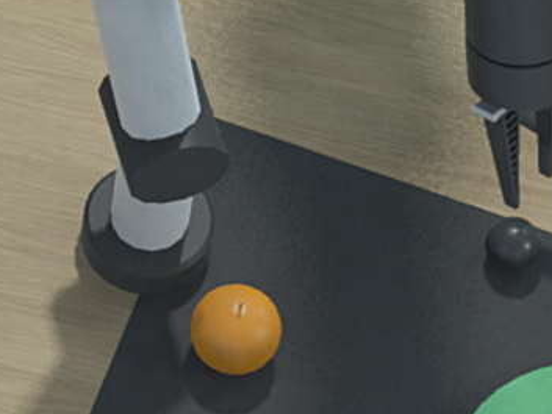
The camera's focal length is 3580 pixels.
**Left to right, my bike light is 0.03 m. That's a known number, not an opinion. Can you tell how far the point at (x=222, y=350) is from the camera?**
2.62 m.

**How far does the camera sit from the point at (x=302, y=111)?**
2.79 m.

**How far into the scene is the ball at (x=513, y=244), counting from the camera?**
2.7 m.

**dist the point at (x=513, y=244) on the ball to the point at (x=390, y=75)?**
0.2 m.

